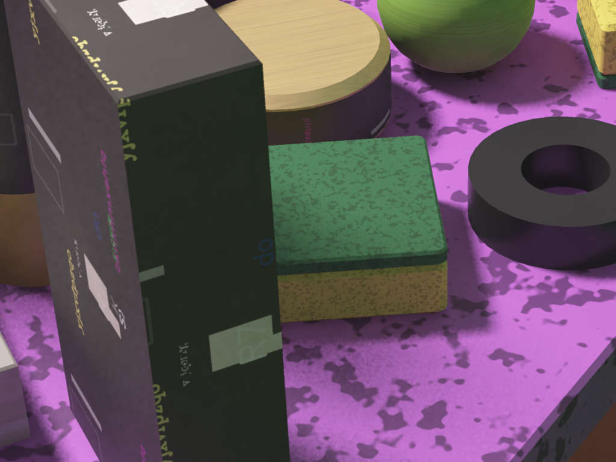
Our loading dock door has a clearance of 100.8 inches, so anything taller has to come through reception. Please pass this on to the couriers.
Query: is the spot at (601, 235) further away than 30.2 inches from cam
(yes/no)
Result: no
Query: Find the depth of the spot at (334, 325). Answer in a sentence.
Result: The depth at the spot at (334, 325) is 24.4 inches.
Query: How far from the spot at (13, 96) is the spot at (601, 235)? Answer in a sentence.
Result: A straight line from the spot at (601, 235) to the spot at (13, 96) would be 8.1 inches long.
